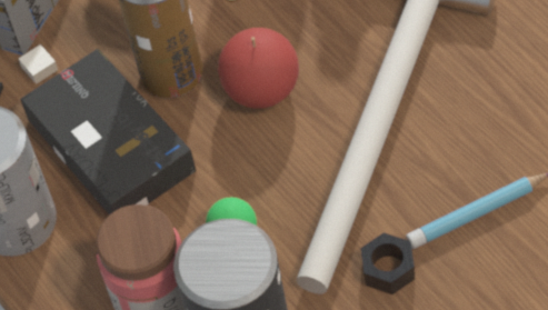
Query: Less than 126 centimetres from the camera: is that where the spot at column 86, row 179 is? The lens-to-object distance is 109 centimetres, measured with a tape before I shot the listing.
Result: yes
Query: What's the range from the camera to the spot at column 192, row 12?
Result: 117 centimetres
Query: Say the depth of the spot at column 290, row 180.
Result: 110 centimetres
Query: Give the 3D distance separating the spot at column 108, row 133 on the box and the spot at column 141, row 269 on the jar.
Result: 14 centimetres
